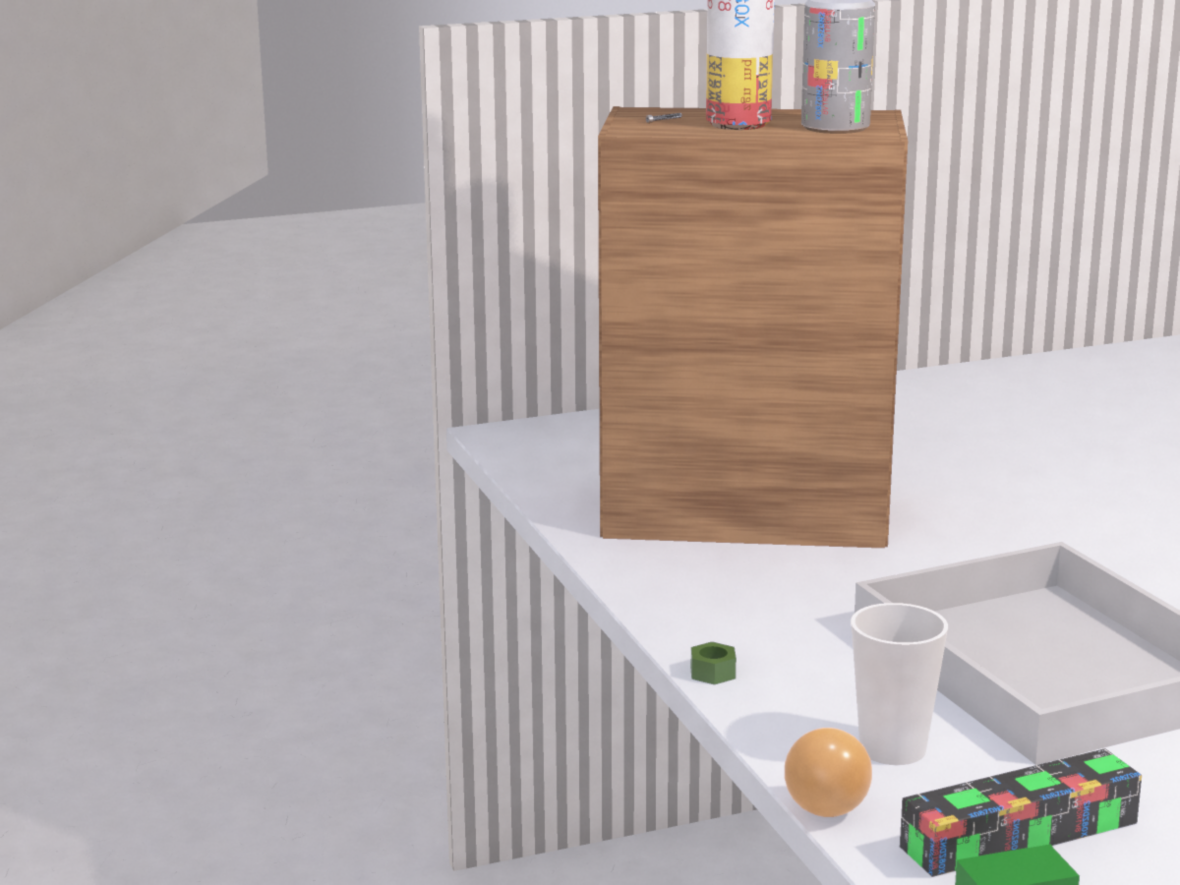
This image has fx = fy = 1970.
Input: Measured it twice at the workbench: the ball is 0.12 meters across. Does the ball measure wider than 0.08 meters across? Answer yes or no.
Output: Yes.
